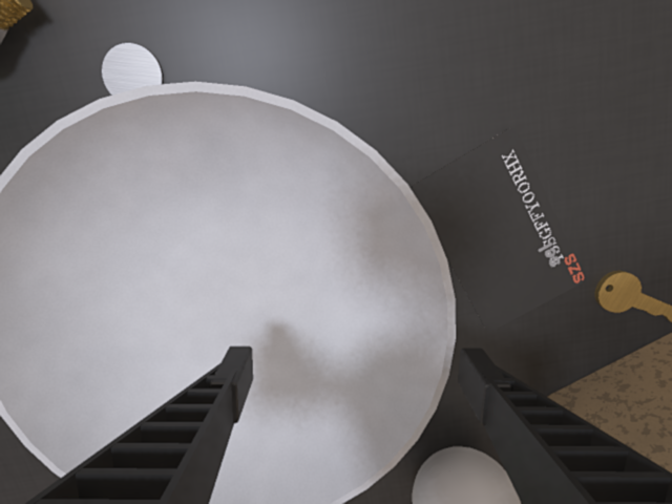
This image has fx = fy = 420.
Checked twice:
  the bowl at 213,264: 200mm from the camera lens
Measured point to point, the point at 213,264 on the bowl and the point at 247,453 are 96mm apart.
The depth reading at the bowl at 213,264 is 200mm.
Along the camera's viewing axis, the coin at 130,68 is 179mm out.
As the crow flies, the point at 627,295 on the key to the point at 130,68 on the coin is 259mm.
